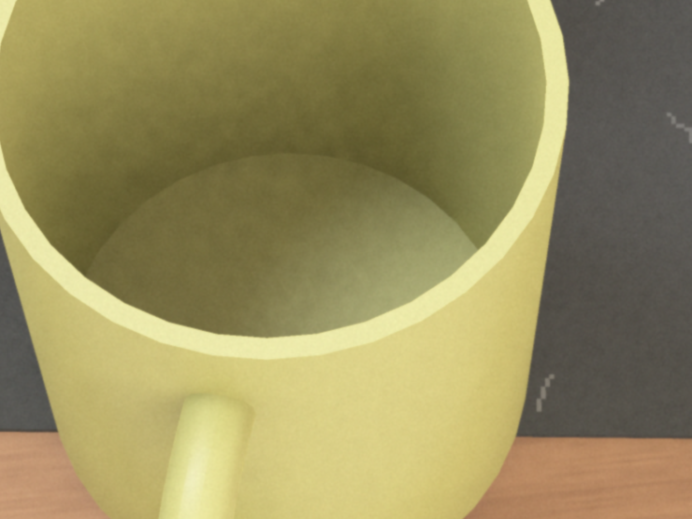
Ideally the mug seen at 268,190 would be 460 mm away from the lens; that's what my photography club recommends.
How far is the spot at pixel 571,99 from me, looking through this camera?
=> 488 mm
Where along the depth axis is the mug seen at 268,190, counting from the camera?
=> 476 mm
